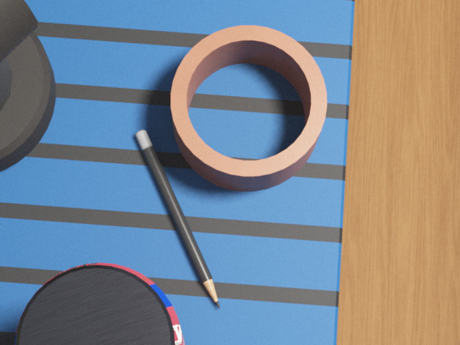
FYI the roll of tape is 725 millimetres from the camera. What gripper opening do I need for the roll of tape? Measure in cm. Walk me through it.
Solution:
Depth = 72.5 cm (as stated)
Edges: (170, 108), (326, 108)
Apparent size = 326 - 170 = 156 px
Focal length: about 1200 px
Real size = depth * apparent size / focal length = 72.5 * 156 / 1200 = 9.4 cm
